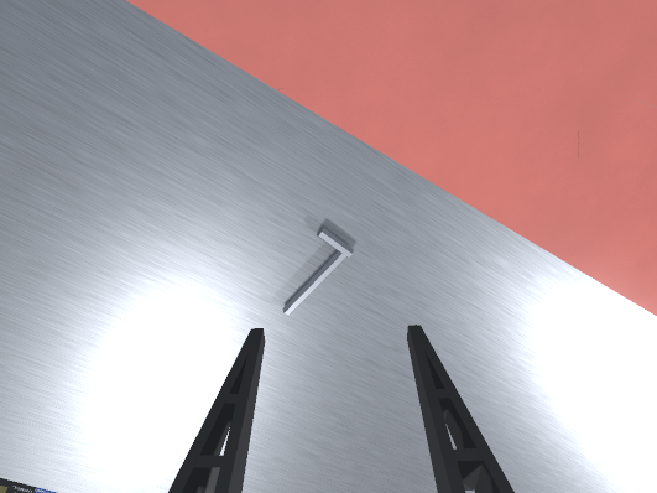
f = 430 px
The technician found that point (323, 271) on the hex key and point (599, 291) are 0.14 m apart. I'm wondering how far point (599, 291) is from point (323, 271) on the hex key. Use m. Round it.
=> 0.14 m.
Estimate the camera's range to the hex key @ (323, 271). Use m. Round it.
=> Approx. 0.19 m.
